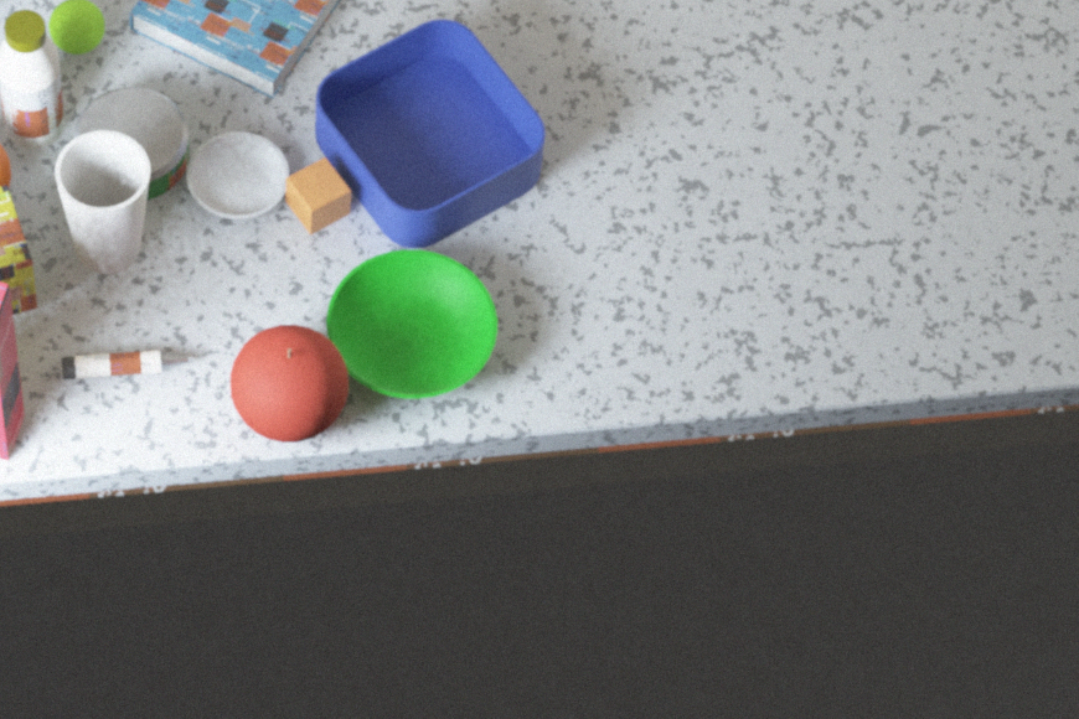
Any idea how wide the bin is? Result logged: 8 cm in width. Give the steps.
Physical size ≈ 8.0 cm (your figure)
Answer: 8.0 cm
